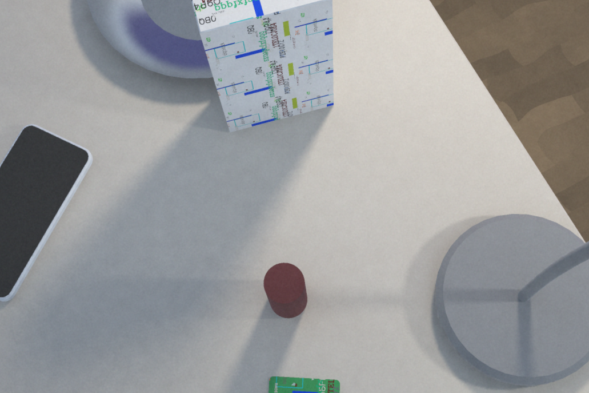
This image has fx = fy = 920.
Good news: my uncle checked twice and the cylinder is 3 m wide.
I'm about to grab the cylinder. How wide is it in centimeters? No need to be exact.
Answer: I think there's been a mix-up: it looks like 3 cm, not 3 m.
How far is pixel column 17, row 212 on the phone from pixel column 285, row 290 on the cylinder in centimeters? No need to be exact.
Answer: 24 cm
